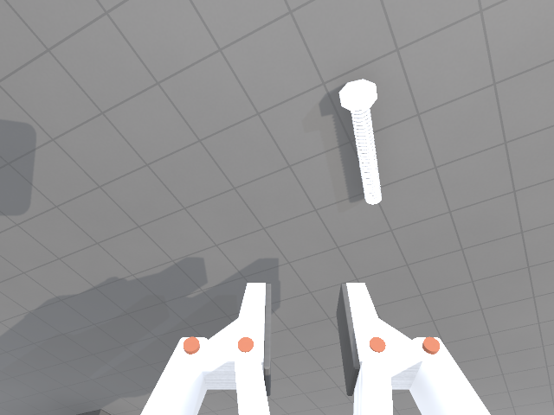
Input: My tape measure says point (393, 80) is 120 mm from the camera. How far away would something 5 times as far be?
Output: 600 mm
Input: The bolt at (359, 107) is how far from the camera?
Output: 116 mm
